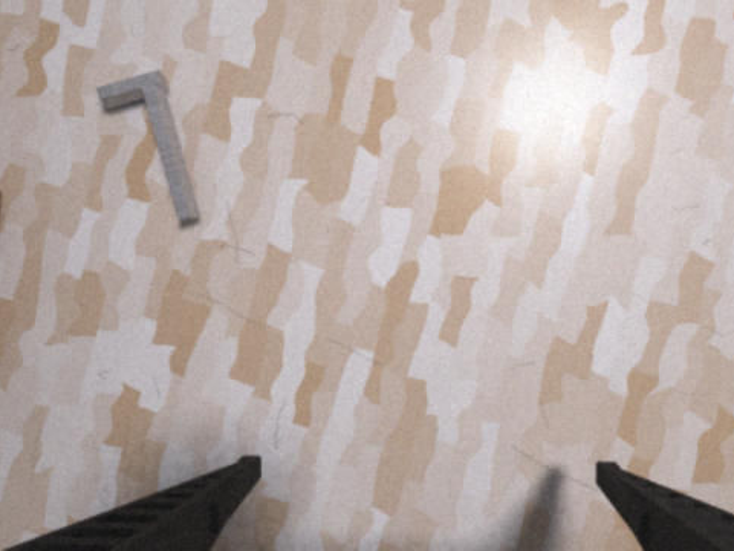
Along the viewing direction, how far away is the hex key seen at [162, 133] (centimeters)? 17 cm
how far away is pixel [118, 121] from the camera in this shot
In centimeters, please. 18 cm
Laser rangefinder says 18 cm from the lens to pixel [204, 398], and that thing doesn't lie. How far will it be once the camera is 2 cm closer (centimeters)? 16 cm
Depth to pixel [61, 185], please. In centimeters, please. 18 cm
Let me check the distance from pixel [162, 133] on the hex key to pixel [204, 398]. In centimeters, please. 10 cm
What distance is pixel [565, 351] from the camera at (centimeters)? 16 cm
